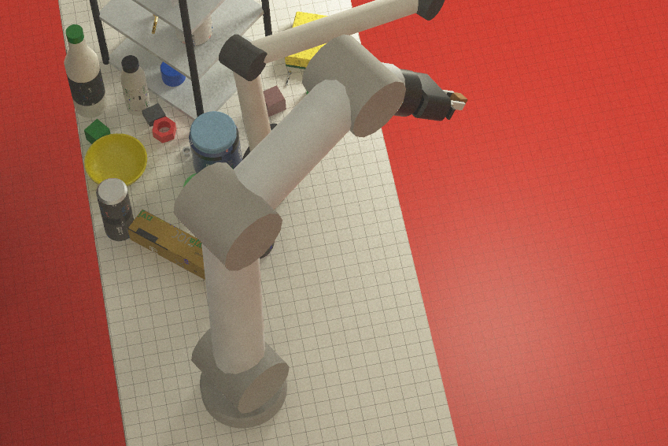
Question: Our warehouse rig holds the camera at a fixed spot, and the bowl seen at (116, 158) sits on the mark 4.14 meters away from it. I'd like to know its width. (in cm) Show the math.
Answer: Distance from the camera ~ 414.0 cm (from the question)
Endpoints: (85, 157), (146, 161)
Size in the image = sqrt((146 - 85)**2 + (161 - 157)**2) = 61 px
Focal length ~ 2280 px
Physical size = distance from the camera * size in the image / focal length = 414.0 * 61 / 2280 = 11.1 cm
